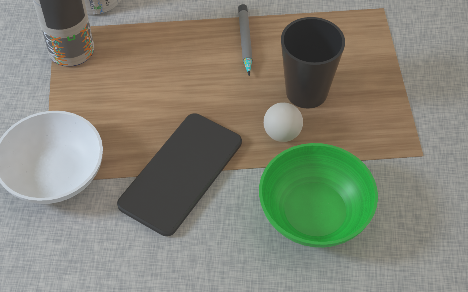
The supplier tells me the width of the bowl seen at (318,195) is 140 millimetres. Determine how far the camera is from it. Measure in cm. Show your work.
True size ≈ 14.0 cm (given)
Endpoints: (259, 195), (377, 195)
Size in the image = 377 − 259 = 118 px
Focal length ≈ 790 px
Depth = focal length × true size / size in the image = 790 × 14.0 / 118 = 93.7 cm
